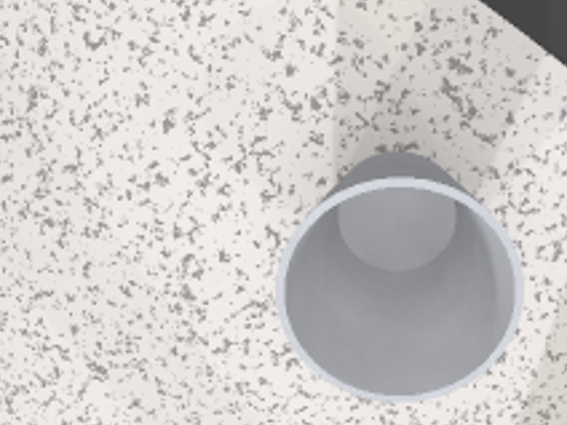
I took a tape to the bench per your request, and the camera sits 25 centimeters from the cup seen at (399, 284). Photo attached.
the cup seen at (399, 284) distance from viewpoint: 25 centimeters
